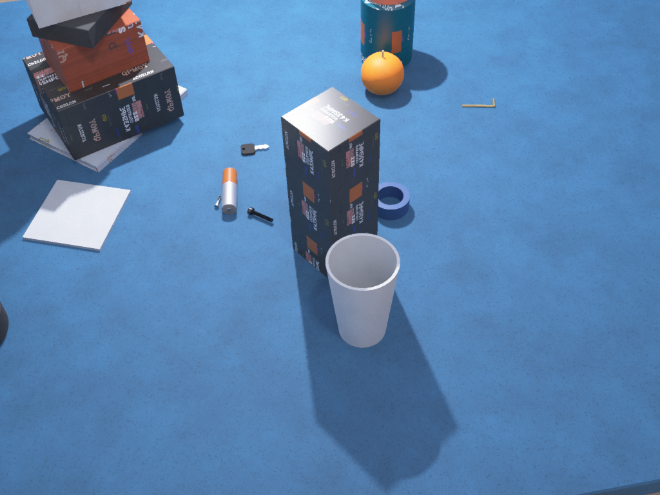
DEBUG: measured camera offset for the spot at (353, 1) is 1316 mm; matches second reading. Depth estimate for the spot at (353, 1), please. 1316 mm
